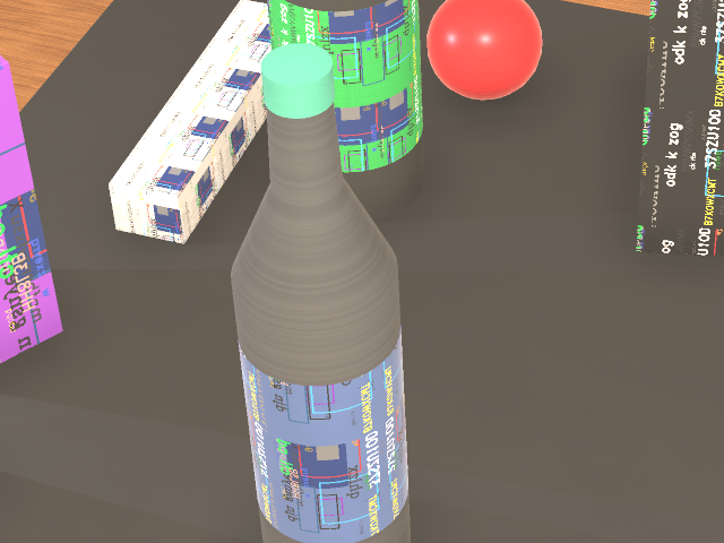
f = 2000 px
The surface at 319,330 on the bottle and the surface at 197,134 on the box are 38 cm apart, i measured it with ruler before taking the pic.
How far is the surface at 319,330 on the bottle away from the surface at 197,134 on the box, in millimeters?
380

